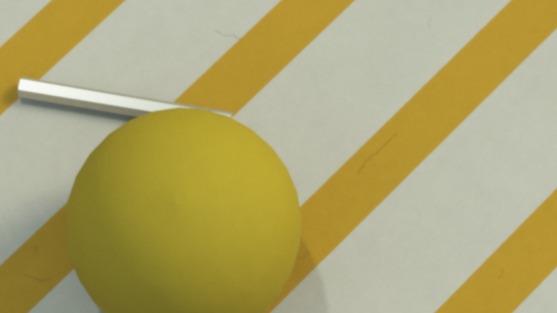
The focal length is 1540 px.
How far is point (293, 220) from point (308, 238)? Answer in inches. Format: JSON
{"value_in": 1.3}
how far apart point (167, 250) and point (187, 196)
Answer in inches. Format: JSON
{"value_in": 0.4}
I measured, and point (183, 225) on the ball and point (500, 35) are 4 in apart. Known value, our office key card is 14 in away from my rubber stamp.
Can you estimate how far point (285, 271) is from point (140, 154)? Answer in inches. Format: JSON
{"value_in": 1.5}
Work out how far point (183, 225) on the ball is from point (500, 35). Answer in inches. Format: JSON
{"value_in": 4}
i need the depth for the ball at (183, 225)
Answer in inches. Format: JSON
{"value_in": 11.5}
